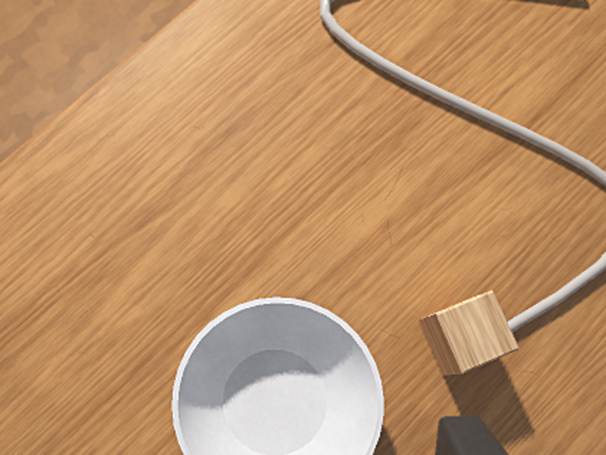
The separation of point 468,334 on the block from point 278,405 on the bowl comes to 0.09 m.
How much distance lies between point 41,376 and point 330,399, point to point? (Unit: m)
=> 0.132
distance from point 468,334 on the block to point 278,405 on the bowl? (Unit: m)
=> 0.09
